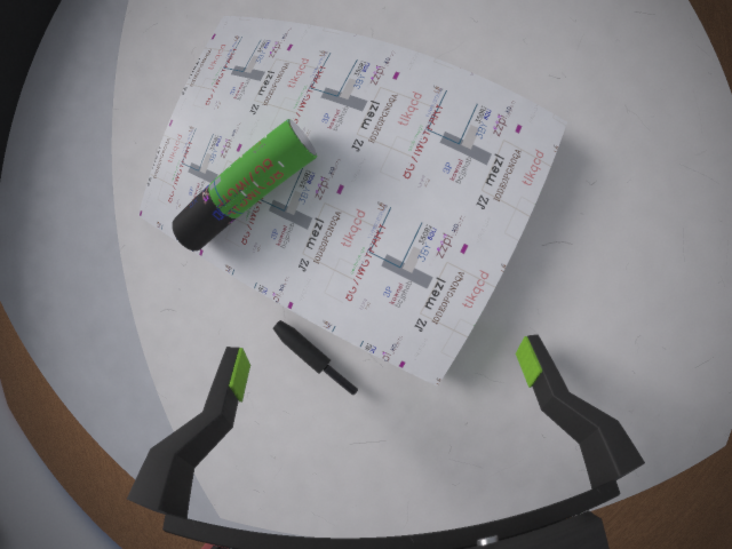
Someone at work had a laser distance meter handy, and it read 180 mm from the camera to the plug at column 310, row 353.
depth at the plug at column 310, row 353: 180 mm
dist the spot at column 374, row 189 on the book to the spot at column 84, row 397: 445 mm
